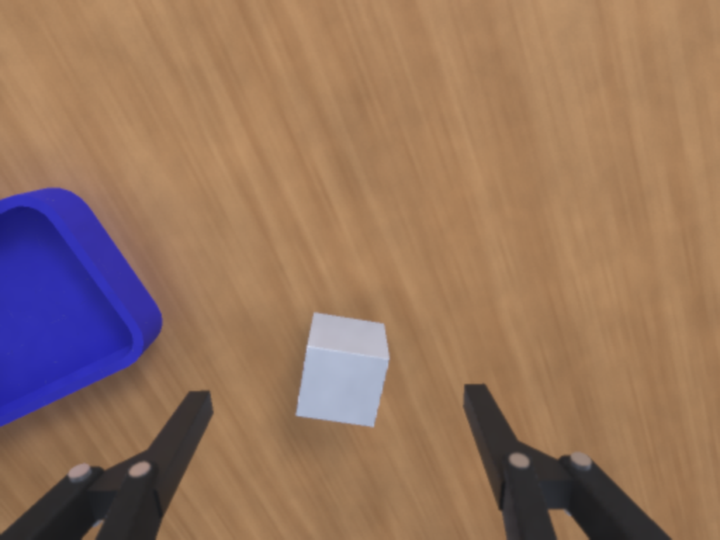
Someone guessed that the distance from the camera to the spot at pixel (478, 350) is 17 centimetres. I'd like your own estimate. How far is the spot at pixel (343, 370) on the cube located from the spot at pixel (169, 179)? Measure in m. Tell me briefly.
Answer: 0.115 m or so.
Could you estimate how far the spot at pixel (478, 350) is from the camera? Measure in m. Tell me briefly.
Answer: Approximately 0.23 m.
